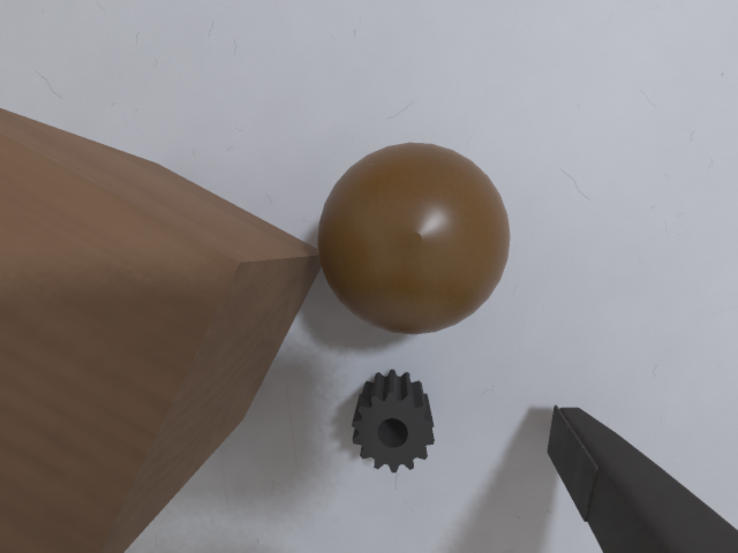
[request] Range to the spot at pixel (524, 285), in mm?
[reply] 101
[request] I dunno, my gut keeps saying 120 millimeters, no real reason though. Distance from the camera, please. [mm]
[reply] 101
